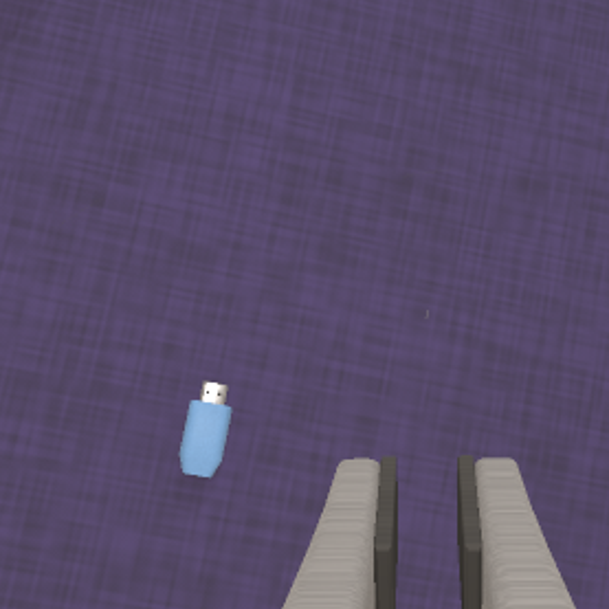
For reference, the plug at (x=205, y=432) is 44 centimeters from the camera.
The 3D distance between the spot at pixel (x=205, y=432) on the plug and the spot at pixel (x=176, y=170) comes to 11.9 centimeters.
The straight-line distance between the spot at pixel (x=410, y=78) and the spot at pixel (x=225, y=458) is 19.7 centimeters.
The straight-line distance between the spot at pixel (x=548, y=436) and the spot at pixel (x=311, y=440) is 10.9 centimeters.
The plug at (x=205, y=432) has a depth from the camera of 44 centimeters.
